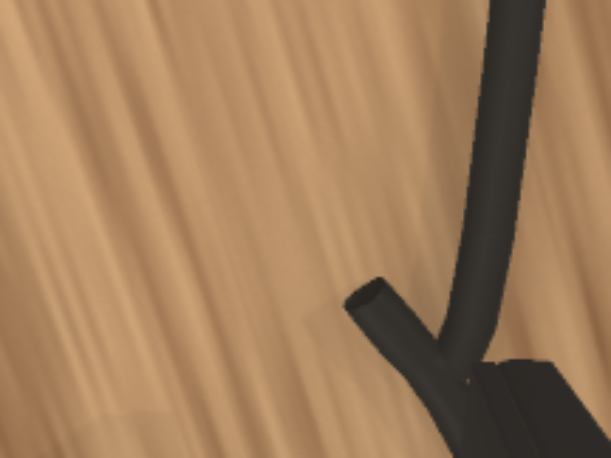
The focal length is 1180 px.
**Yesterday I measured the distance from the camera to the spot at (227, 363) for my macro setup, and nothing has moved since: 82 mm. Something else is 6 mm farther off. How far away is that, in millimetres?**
88 mm.

